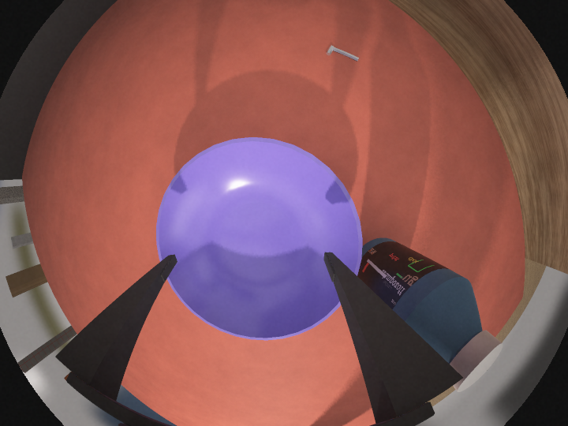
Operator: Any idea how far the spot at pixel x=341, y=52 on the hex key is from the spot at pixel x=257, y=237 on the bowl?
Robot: 0.21 metres
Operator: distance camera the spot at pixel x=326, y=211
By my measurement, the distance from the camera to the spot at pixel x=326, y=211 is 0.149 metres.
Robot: 0.149 metres
